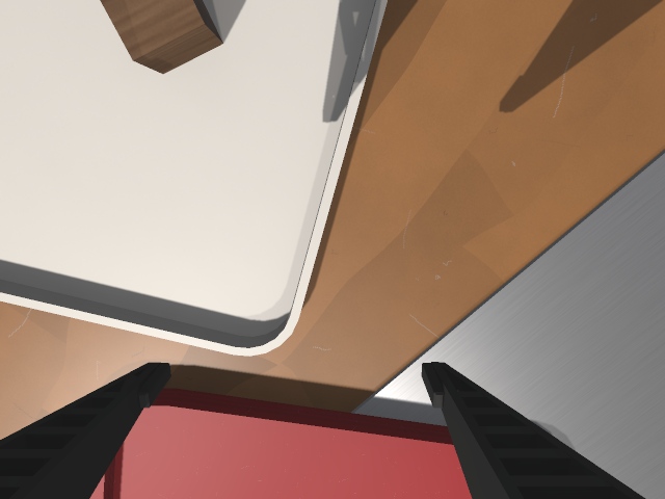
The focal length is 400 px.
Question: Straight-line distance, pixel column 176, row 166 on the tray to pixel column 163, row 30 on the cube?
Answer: 2.3 inches

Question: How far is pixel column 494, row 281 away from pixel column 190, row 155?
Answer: 6.2 inches

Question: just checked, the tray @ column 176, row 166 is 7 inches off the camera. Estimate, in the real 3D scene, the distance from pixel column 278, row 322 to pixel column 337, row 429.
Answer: 2.4 inches

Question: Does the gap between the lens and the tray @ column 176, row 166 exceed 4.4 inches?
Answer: Yes

